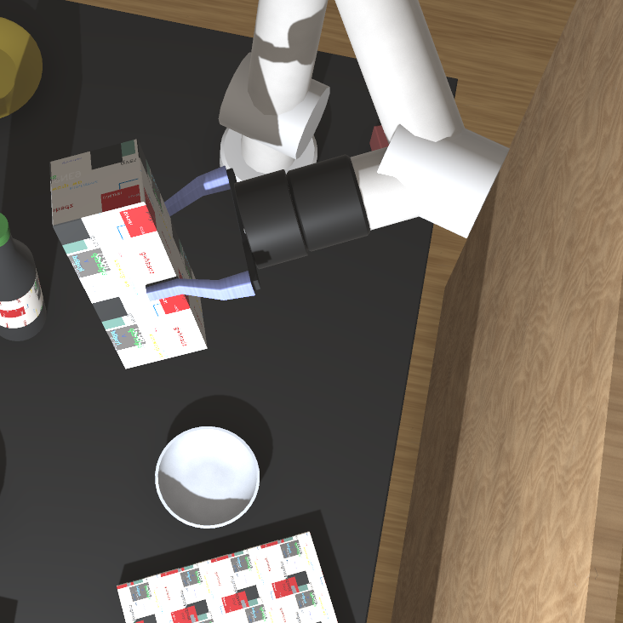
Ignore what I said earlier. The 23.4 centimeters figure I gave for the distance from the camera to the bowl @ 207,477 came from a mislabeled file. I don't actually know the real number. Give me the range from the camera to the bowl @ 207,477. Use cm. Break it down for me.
Real span ≈ 10.6 cm
Opposite edges: (155, 477), (259, 477)
Apparent span = 259 − 155 = 104 px
Focal length ≈ 1410 px
Depth = focal length × real span / apparent span = 1410 × 10.6 / 104 = 143.7 cm
